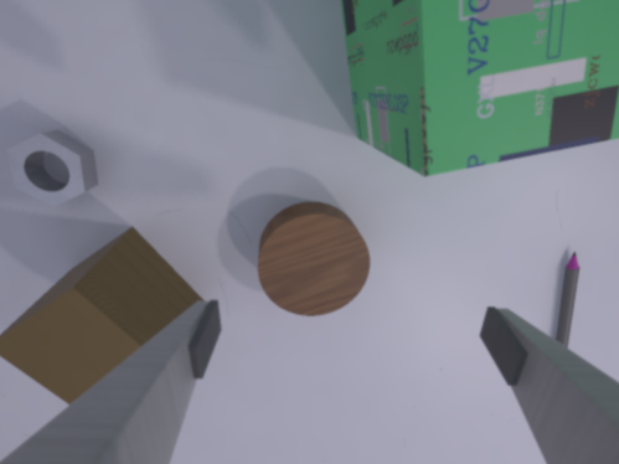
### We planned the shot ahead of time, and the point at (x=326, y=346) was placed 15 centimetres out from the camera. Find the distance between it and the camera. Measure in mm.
150 millimetres

